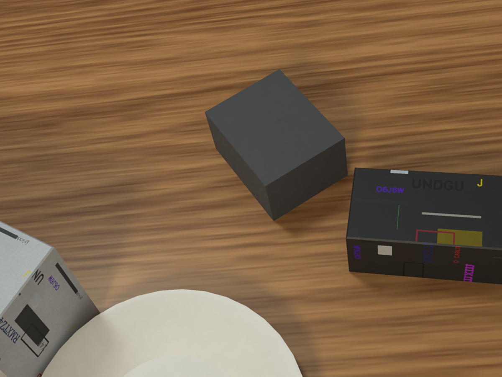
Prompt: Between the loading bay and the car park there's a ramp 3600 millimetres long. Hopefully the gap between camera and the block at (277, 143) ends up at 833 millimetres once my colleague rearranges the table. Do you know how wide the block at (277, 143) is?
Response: 64 millimetres or so.

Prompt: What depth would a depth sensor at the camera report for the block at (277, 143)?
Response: That's 447 millimetres.

